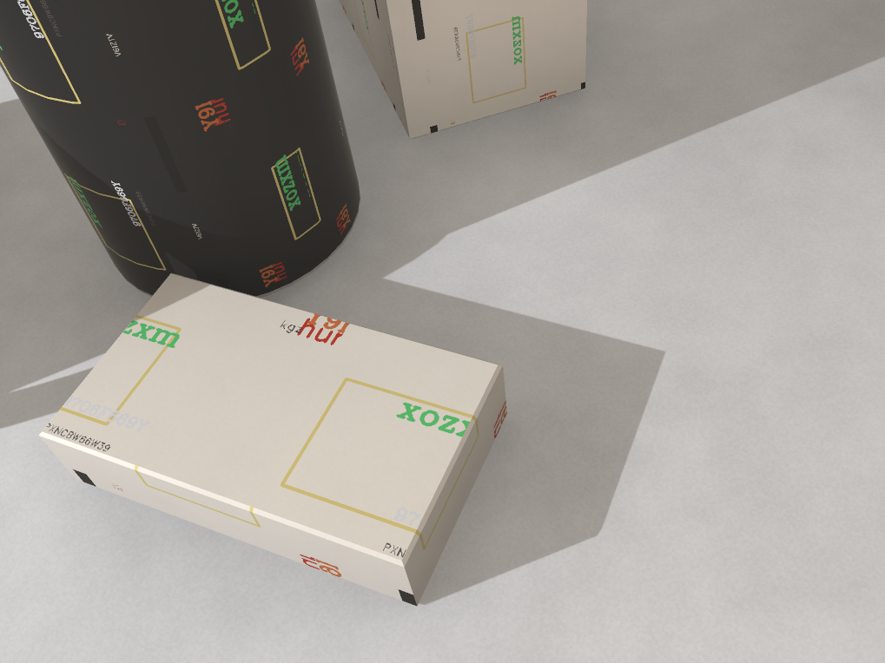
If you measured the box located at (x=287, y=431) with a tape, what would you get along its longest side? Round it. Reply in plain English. About 9 centimetres.
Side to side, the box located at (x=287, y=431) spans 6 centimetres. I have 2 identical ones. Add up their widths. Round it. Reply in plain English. It works out to 12 centimetres.
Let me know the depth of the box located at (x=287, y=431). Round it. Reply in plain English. It's 21 centimetres away.
